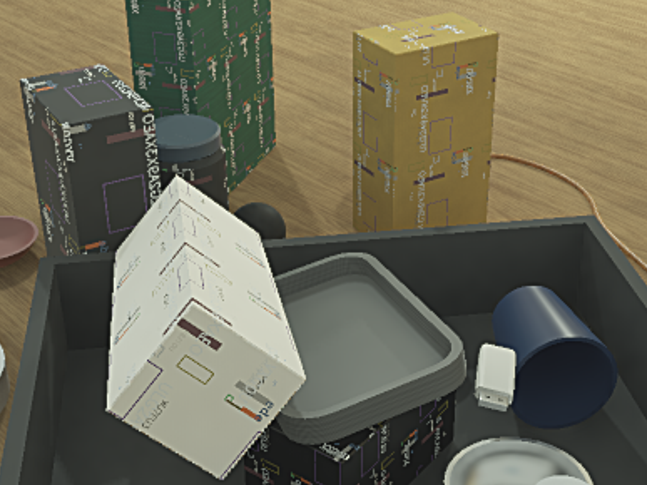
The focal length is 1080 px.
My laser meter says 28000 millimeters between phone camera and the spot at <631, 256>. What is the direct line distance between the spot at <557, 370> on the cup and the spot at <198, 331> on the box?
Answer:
It comes to 312 millimeters.
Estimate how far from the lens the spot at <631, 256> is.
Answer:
28000 millimeters can't be right. It looks like about 885 millimeters.
